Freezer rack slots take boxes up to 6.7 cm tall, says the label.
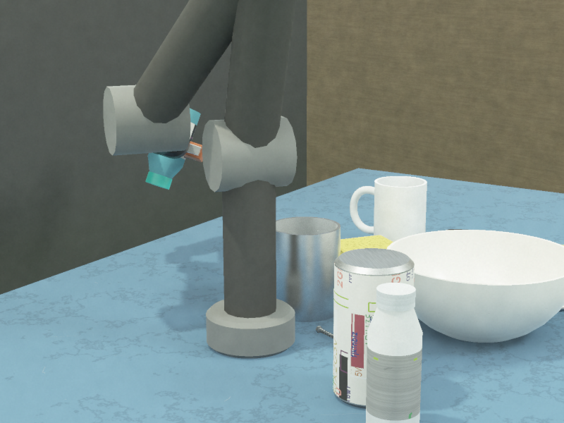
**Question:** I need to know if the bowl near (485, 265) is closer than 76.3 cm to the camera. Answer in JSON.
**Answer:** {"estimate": false}

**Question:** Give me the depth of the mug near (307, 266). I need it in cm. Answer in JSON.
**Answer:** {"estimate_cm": 100.1}

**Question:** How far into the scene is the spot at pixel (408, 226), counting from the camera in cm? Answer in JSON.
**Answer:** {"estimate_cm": 122.7}

